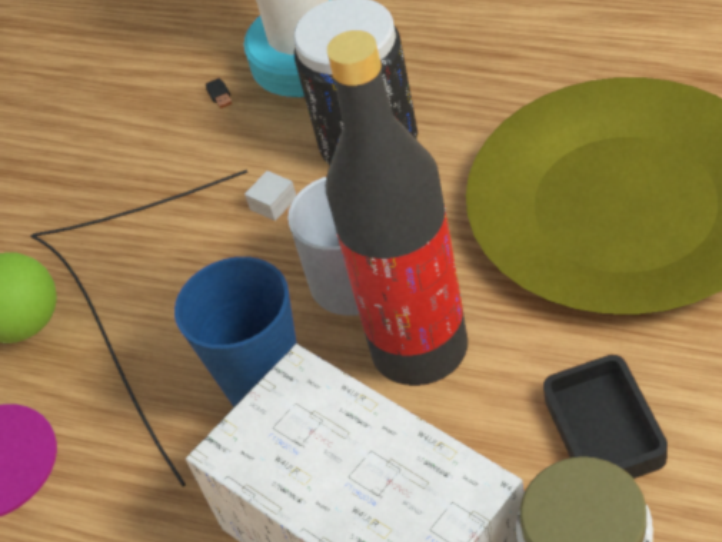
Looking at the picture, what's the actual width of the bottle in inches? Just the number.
3
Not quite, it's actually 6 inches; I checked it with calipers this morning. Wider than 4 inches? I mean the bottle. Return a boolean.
True
